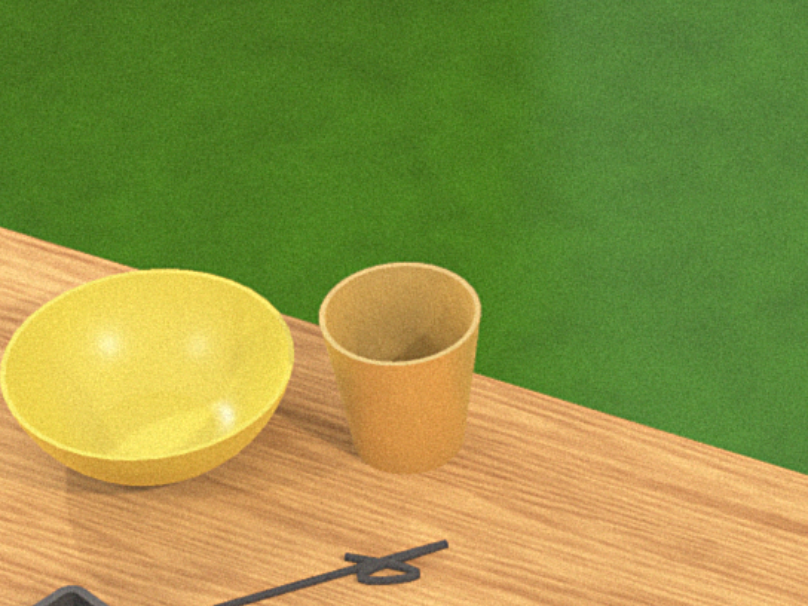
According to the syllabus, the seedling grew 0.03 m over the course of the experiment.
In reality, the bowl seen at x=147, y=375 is 0.16 m wide.
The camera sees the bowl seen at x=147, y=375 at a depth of 2.63 m.
